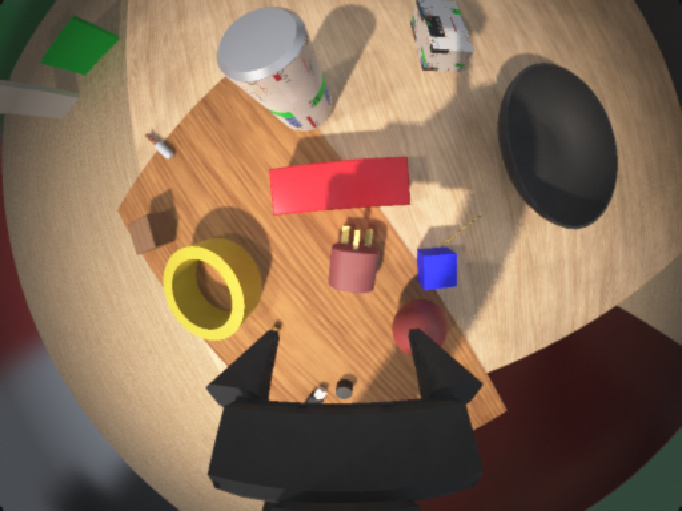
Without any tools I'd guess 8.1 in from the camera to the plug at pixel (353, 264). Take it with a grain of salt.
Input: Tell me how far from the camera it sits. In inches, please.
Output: 8.8 in
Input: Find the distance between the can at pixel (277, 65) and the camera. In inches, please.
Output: 4.2 in
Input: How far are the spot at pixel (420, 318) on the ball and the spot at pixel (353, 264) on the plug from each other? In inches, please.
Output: 3 in
